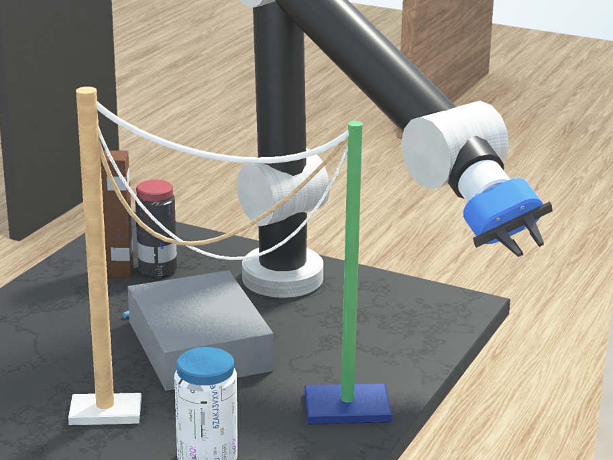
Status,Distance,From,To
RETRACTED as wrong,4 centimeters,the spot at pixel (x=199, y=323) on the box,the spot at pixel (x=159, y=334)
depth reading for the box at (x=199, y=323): 191 centimeters
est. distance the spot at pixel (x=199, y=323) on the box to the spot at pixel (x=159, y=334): 6 centimeters
